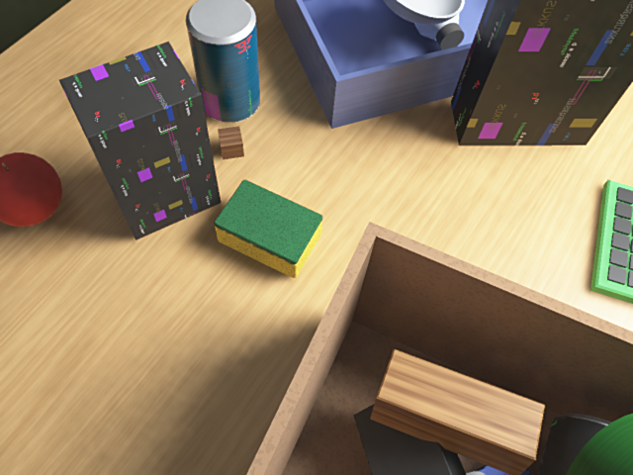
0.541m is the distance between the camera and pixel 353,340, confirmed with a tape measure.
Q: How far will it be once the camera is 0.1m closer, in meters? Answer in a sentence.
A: That would be 0.441m.
